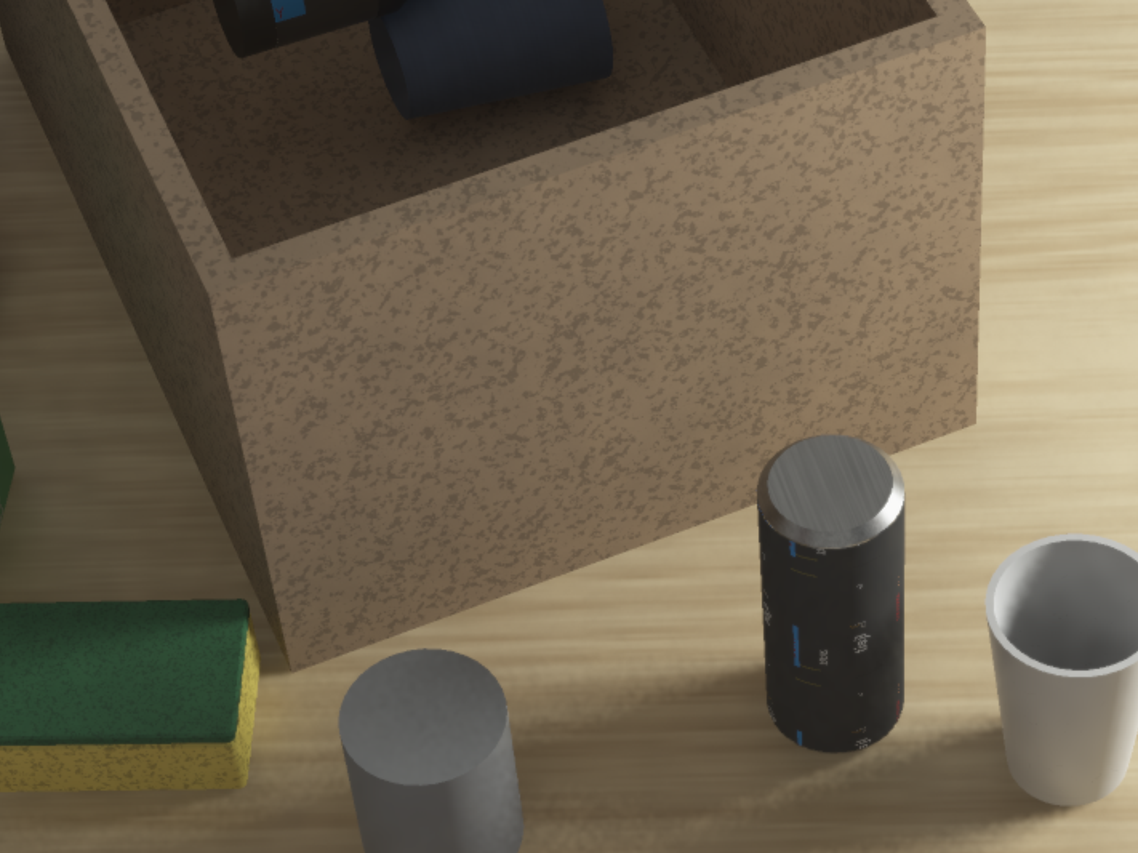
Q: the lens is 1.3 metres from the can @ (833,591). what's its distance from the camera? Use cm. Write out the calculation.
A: Distance from the camera ≈ 130.0 cm, as given
So the depth is 130.0 cm.
